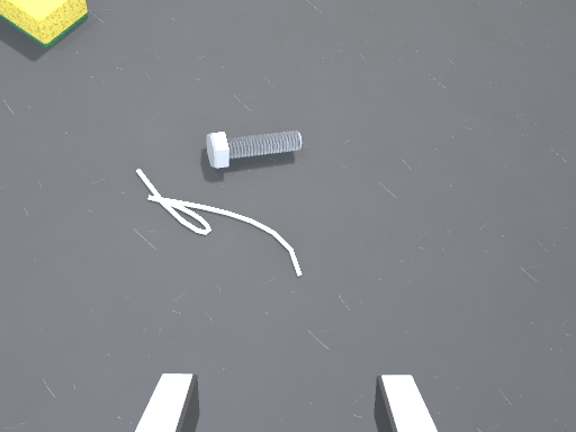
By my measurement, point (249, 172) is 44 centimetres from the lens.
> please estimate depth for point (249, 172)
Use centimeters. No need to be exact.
44 centimetres
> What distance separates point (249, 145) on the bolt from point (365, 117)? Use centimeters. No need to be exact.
15 centimetres
